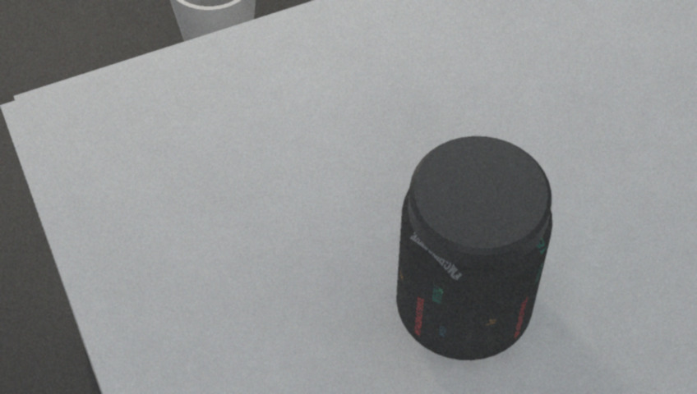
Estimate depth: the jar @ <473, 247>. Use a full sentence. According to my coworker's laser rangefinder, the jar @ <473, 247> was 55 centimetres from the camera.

Seen from the camera, the jar @ <473, 247> lies at a depth of 55 centimetres.

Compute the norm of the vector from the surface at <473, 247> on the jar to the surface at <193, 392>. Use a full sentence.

A straight line from the surface at <473, 247> on the jar to the surface at <193, 392> would be 15.6 centimetres long.

